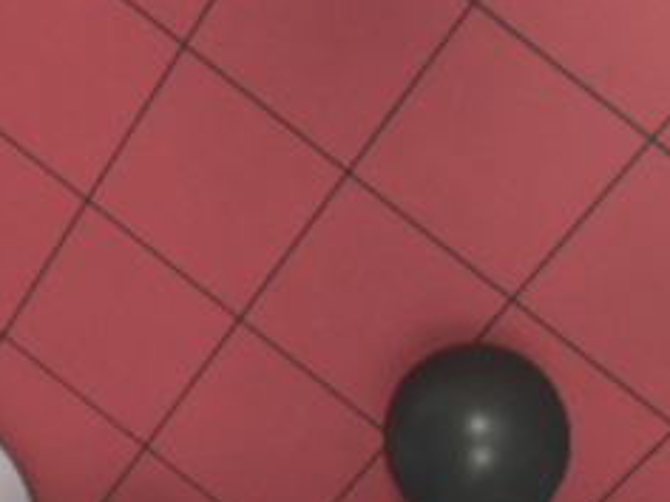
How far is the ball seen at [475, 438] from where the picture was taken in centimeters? 16.8cm
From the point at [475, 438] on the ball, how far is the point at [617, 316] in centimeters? 4.8cm
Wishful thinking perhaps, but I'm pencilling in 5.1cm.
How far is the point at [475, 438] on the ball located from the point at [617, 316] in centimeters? 4.8cm
